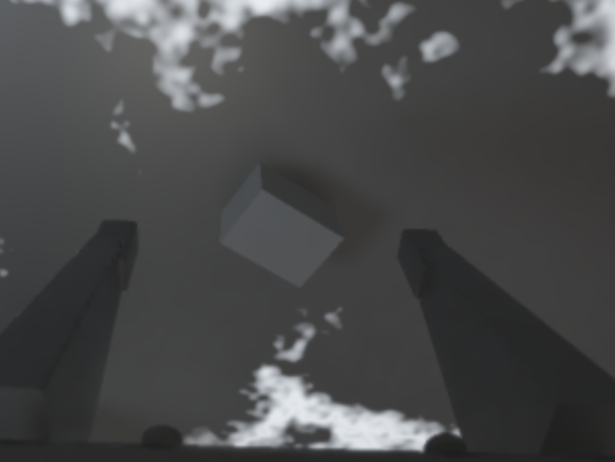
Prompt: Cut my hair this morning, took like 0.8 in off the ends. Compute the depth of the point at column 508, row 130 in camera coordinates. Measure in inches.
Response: 8.6 in, roughly.

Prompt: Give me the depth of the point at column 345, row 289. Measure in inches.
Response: Estimated at 9.8 in.

